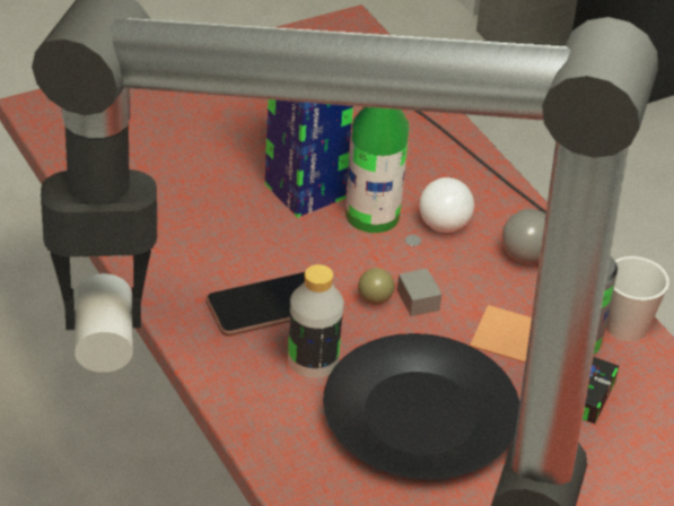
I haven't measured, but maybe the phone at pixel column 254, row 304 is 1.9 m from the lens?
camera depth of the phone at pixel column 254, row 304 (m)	2.1
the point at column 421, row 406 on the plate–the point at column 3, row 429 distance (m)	1.17
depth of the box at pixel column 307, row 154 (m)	2.17
